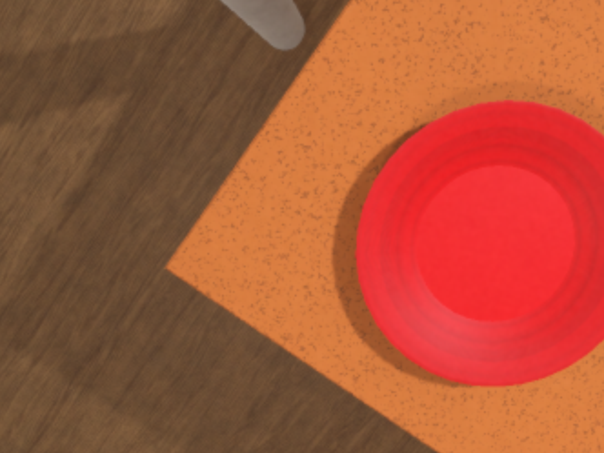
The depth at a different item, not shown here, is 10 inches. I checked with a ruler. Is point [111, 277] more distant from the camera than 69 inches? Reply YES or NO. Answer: NO.
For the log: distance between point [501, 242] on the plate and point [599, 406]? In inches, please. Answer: 6
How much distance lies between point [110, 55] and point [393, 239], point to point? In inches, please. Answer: 45
